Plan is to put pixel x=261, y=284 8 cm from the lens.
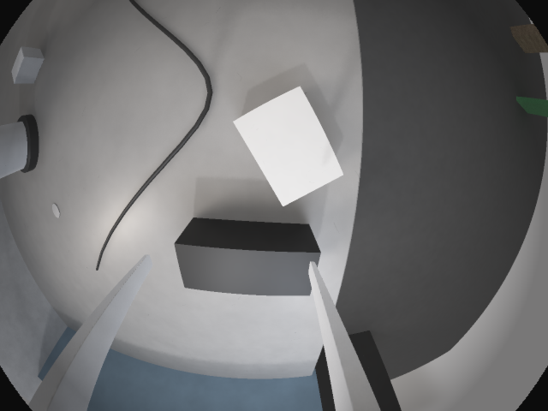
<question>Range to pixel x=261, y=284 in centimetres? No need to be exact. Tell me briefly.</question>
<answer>It's roughly 15 cm from the lens.</answer>
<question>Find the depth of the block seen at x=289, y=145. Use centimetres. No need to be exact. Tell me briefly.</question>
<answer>Close to 12 cm.</answer>
